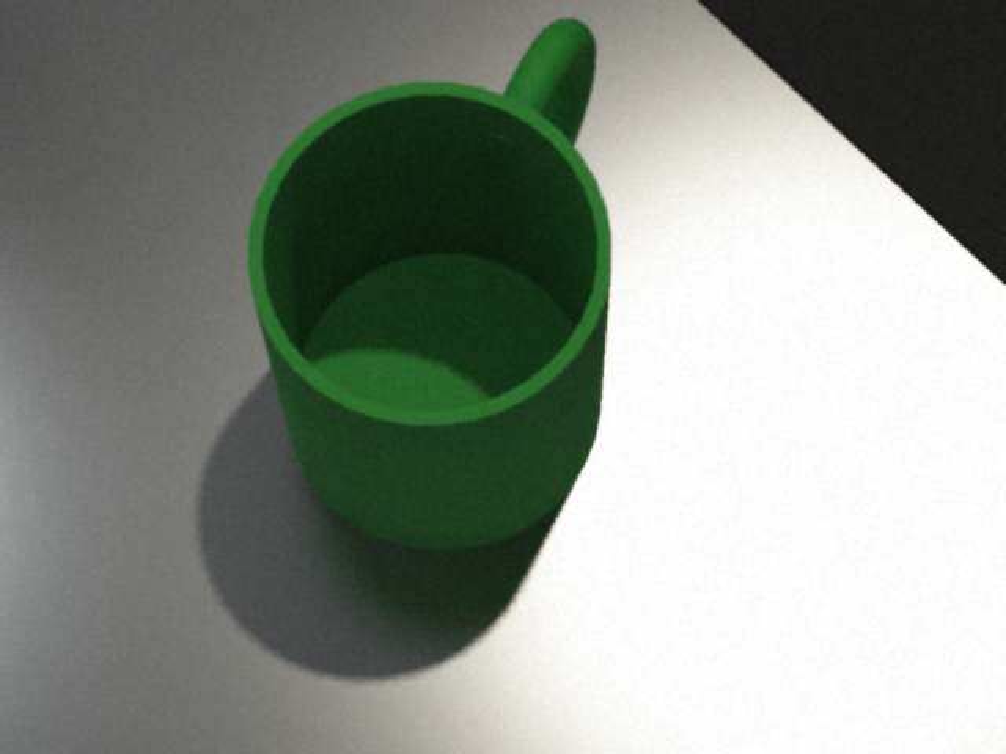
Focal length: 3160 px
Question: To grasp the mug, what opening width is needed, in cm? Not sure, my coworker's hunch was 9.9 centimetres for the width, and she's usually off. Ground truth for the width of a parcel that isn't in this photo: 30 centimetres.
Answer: 7.2 centimetres.

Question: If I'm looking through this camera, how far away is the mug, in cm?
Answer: 73.7 centimetres.

